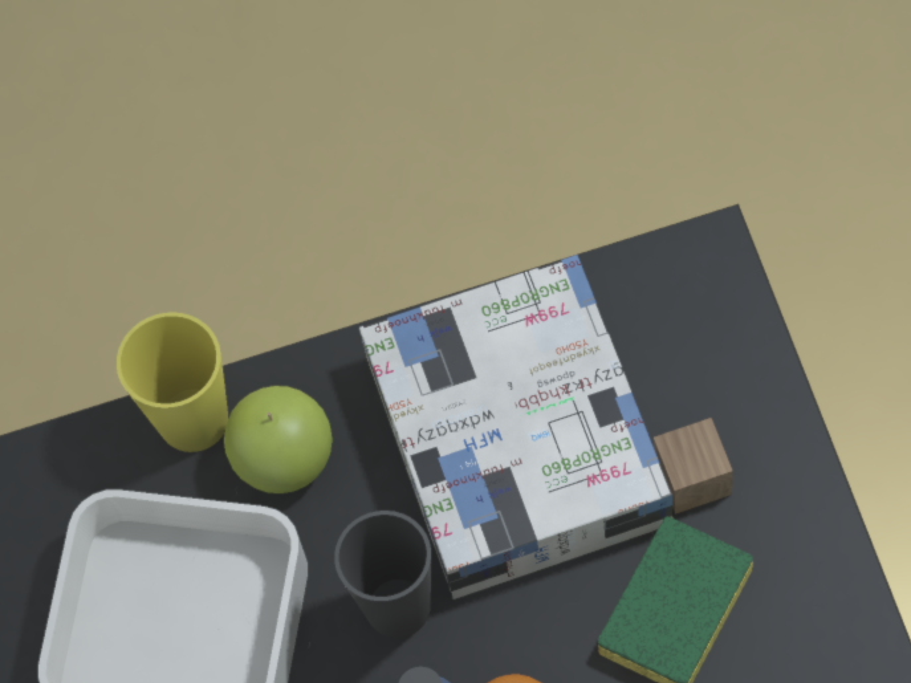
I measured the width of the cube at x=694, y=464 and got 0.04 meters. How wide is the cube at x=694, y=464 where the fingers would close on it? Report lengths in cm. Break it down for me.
Actual size = 4.0 cm (your figure)
No estimate is needed, so the answer is 4.0 cm.
